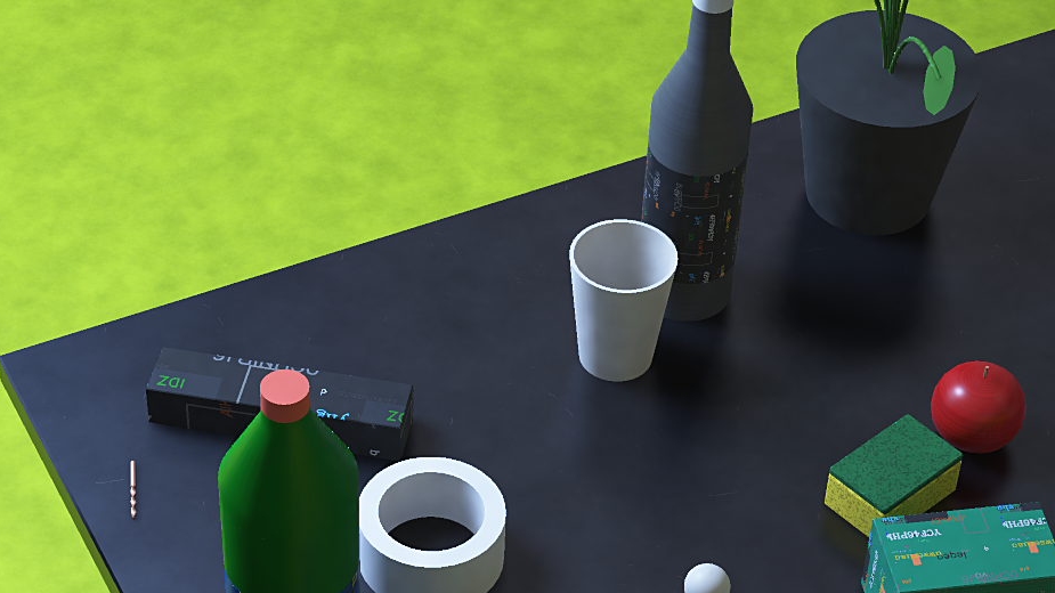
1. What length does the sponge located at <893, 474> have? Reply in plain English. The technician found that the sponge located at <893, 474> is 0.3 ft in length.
Based on your figure, 0.3 ft.
